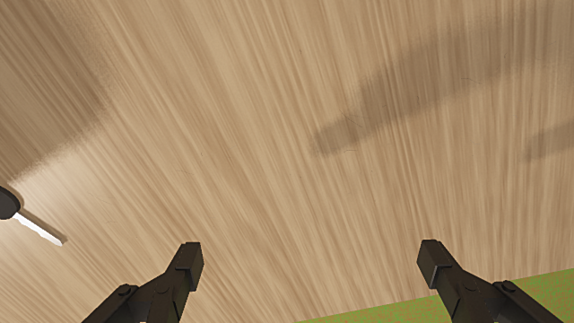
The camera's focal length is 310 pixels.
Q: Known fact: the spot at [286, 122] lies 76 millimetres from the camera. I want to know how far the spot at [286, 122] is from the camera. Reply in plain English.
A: The camera sees the spot at [286, 122] at a depth of 76 millimetres.
